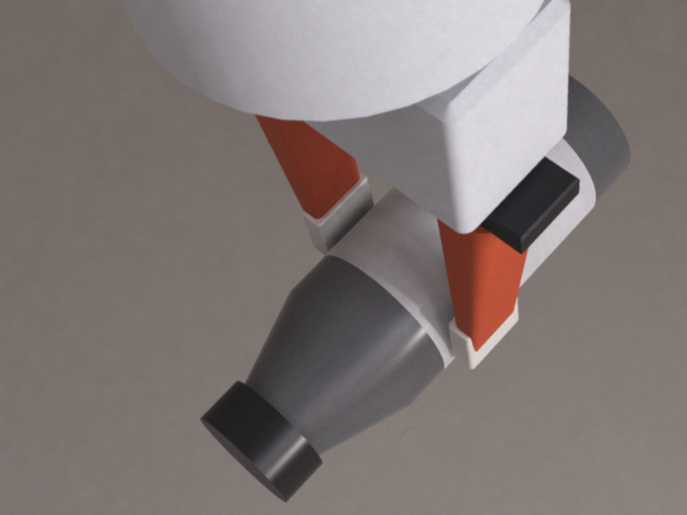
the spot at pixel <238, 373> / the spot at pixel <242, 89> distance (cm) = 61
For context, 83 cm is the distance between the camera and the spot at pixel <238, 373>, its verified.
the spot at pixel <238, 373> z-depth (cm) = 83
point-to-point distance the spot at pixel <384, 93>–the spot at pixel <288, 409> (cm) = 14
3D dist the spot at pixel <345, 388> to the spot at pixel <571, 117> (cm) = 10
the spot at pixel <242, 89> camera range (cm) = 19
